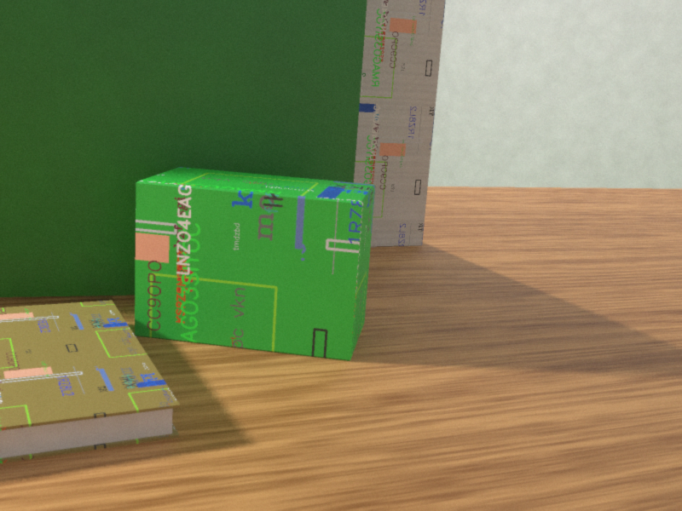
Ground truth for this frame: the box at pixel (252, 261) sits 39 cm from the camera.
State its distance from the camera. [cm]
39 centimetres.

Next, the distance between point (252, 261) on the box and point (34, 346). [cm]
10.7 centimetres.

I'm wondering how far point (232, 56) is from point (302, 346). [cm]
17.3 centimetres.

